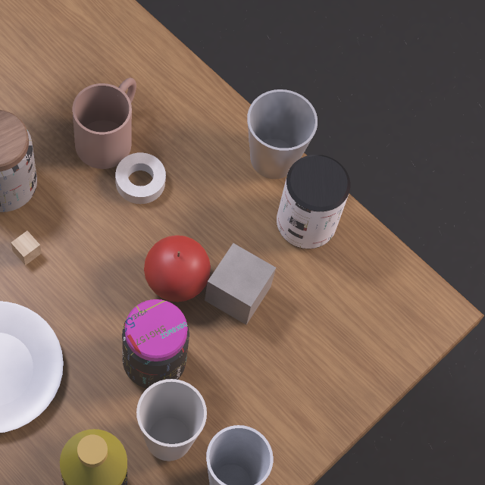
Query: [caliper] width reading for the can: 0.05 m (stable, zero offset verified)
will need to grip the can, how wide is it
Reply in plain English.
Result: The can measures 0.05 m across.
